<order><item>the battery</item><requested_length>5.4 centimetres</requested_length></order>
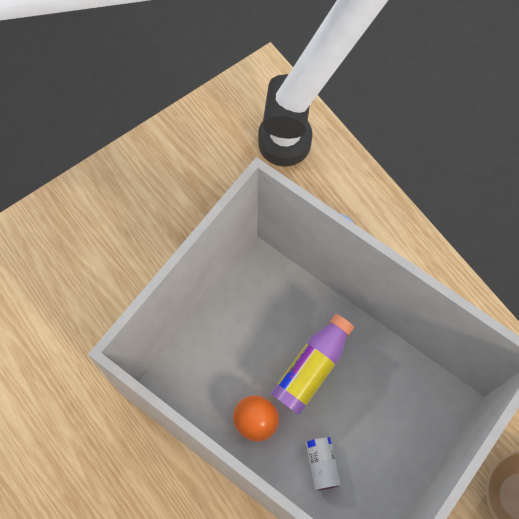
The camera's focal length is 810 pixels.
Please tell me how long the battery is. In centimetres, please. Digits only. 6.2
